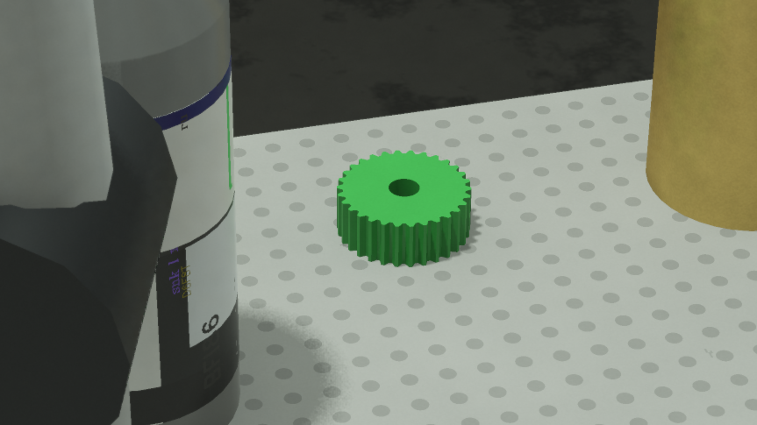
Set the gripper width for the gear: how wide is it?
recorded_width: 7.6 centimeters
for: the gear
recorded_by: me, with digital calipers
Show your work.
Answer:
Real span ≈ 7.6 cm (as stated)
There's nothing to calculate: the width is 7.6 cm.
